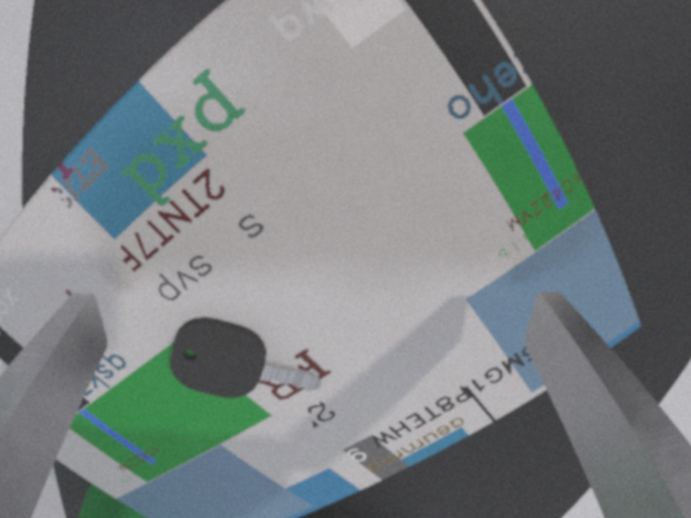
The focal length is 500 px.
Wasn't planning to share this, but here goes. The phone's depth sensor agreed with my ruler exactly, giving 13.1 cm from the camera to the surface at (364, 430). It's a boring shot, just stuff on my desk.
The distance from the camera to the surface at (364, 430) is 13.1 cm.
